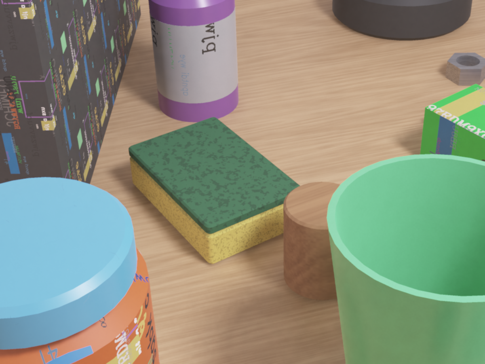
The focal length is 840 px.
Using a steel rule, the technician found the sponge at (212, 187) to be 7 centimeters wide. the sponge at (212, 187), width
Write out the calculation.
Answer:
Real size = 7.0 cm, as given
There's nothing to calculate: the width is 7.0 cm.
